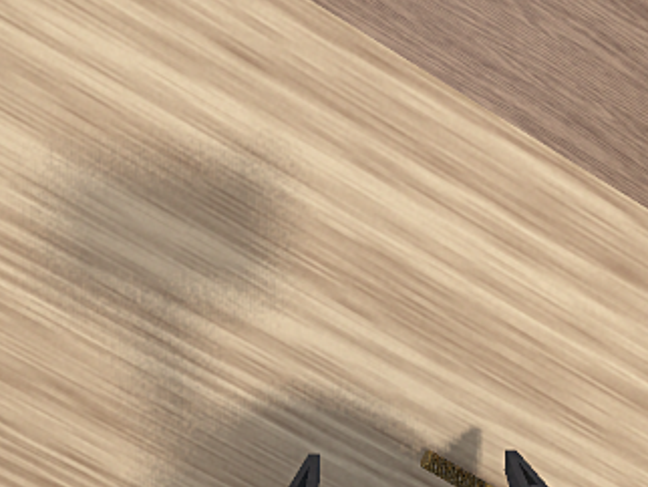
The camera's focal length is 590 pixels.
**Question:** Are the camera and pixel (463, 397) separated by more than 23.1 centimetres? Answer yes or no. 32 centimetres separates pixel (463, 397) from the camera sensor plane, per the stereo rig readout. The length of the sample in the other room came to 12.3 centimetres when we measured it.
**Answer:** yes

